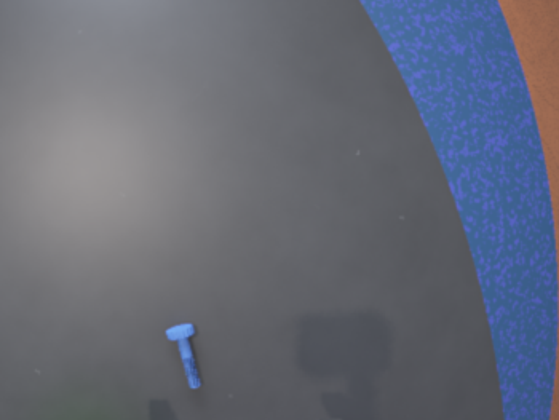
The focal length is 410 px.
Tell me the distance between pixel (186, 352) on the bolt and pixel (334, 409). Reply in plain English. The direct distance between pixel (186, 352) on the bolt and pixel (334, 409) works out to 100 millimetres.
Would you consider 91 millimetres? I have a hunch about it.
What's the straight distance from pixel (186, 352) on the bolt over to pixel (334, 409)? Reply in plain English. In the real scene, pixel (186, 352) on the bolt and pixel (334, 409) are separated by 100 millimetres, point to point.
